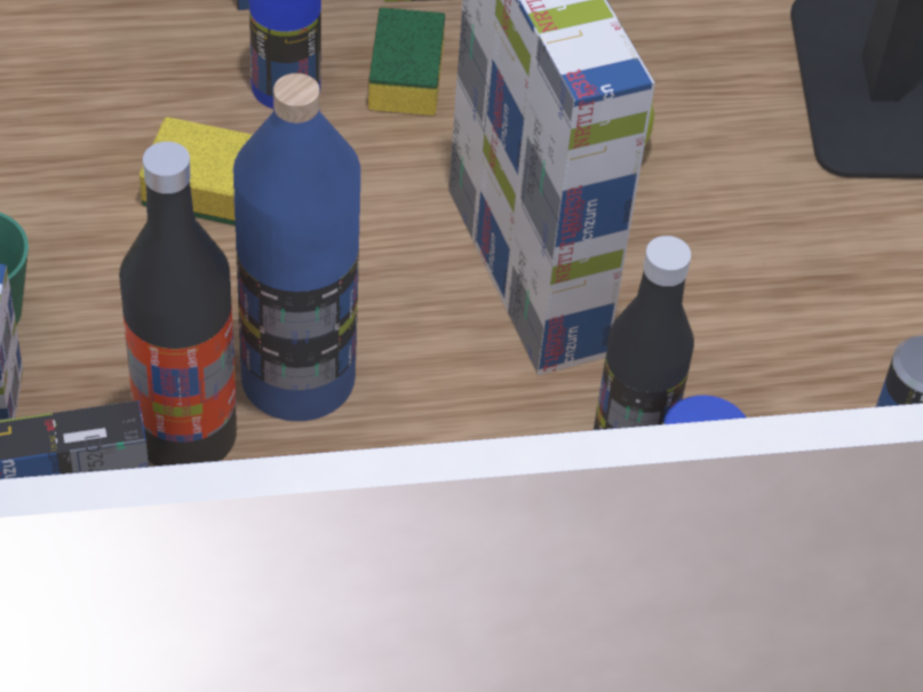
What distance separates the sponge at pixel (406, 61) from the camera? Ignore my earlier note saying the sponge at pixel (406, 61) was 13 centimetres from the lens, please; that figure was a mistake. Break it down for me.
Actual size ≈ 5.8 cm
Edges: (372, 58), (440, 64)
Apparent size = √((440 − 372)² + (64 − 58)²) = 68 px
Focal length ≈ 2190 px
Distance = focal length × actual size / apparent size = 2190 × 5.8 / 68 = 186.8 cm
